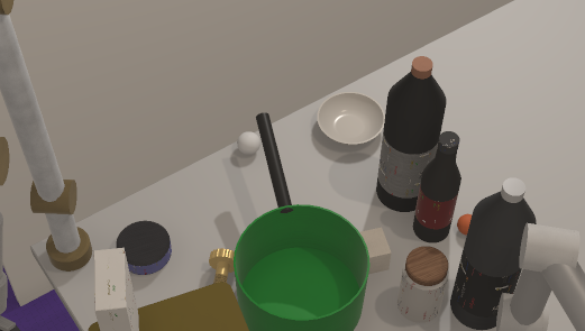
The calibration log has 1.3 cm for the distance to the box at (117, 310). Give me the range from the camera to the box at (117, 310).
It looks closer to 1.29 metres, so I'd double-check that 1.3 cm.
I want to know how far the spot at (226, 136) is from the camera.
2.33 metres
